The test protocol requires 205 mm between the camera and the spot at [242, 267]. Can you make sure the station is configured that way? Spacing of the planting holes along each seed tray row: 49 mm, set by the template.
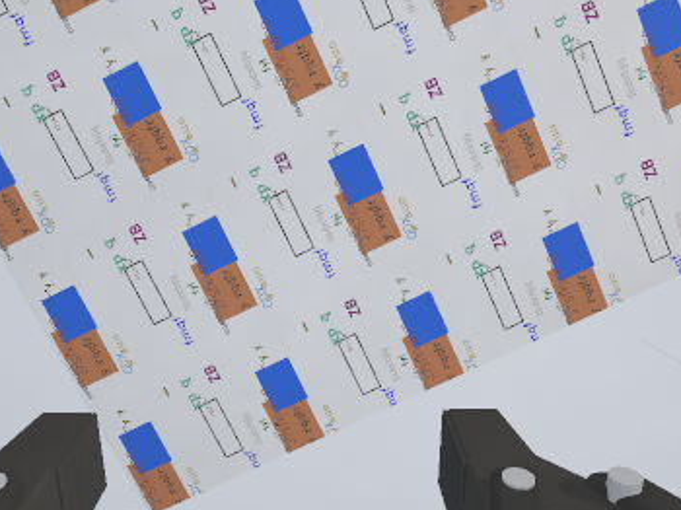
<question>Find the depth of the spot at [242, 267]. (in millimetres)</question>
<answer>Close to 210 mm.</answer>
